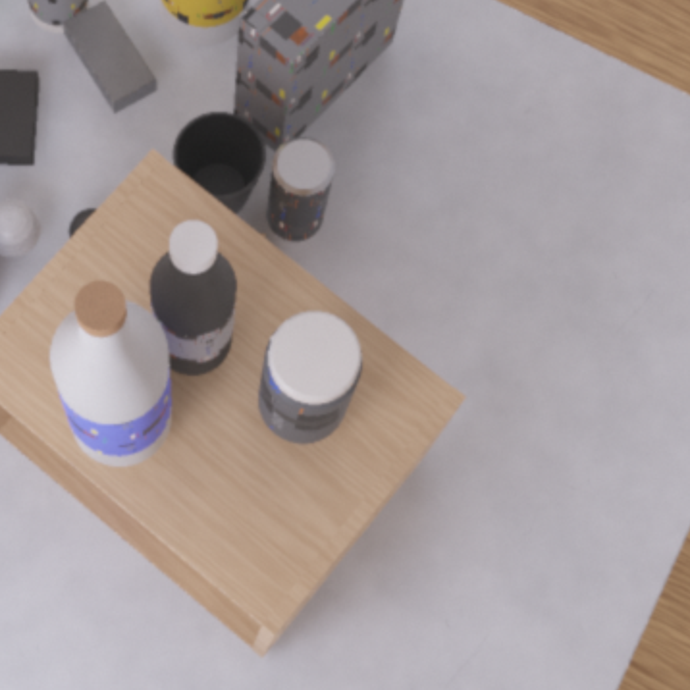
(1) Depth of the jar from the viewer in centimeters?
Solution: 111.2
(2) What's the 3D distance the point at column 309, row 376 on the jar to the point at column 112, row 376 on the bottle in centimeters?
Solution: 15
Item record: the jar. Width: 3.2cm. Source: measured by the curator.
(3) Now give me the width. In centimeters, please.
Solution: 3.2
